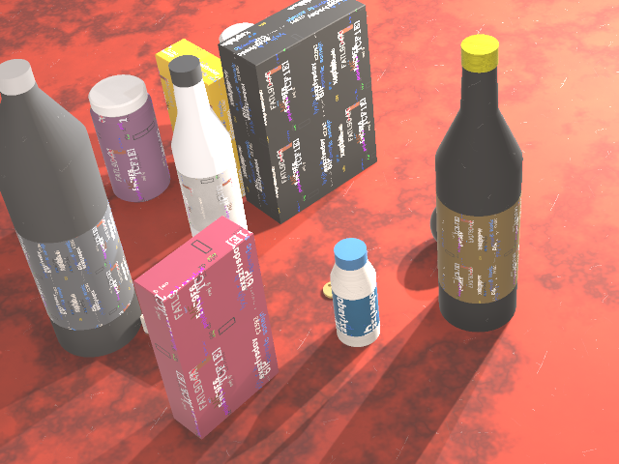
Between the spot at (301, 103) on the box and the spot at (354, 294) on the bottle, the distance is 0.23 m.
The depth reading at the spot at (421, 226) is 1.14 m.
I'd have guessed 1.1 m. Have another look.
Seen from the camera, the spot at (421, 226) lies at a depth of 1.14 m.
